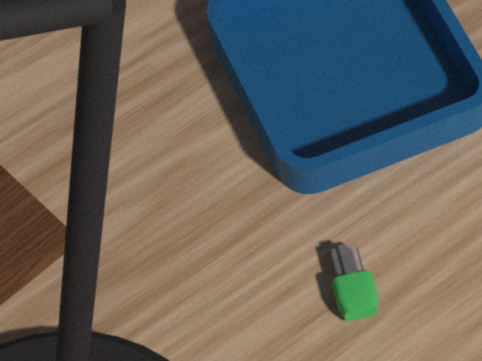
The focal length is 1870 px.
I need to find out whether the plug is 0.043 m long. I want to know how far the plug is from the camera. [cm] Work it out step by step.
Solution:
Actual span ≈ 3.4 cm
Edge pixels: (343, 244), (361, 317)
Apparent span = √((361 − 343)² + (317 − 244)²) = 75 px
Distance from the camera = focal length × actual span ÷ apparent span = 1870 × 3.4 ÷ 75 = 84.8 cm
